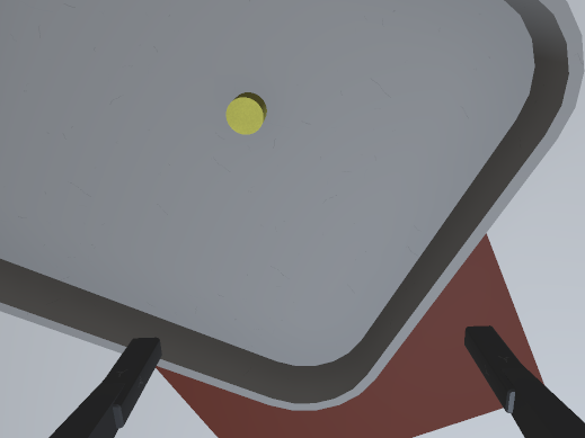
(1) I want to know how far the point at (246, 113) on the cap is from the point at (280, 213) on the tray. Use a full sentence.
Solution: The 3D distance between the point at (246, 113) on the cap and the point at (280, 213) on the tray comes to 2.5 inches.
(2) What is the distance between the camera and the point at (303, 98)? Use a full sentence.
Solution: In camera coordinates, the point at (303, 98) has a depth of 8.3 inches.
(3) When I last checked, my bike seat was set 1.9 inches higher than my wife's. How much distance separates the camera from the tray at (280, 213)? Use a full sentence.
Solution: The distance between the lens and the tray at (280, 213) is 9.5 inches.
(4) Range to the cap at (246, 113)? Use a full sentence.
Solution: The z-distance from the camera to the cap at (246, 113) is 7.9 inches.
